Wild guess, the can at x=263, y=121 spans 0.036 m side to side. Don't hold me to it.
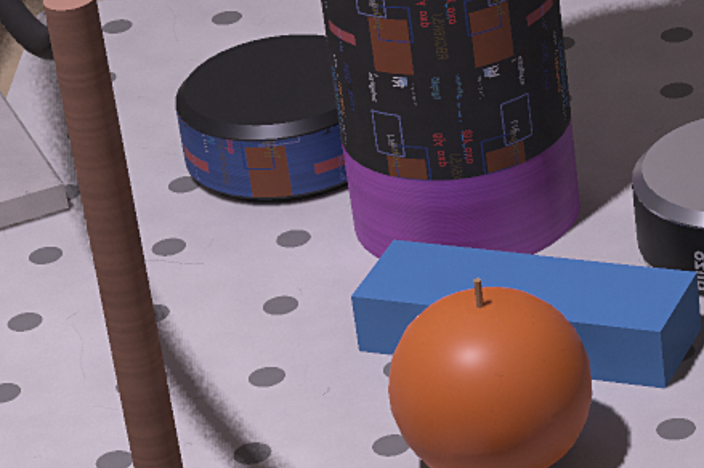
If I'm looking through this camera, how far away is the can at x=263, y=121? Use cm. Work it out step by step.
Real span ≈ 6.4 cm
Edges: (179, 134), (335, 111)
Span in the image = sqrt((335 - 179)^2 + (134 - 111)^2) = 158 px
Focal length ≈ 3310 px
Depth = focal length * real span / span in the image = 3310 * 6.4 / 158 = 134.1 cm
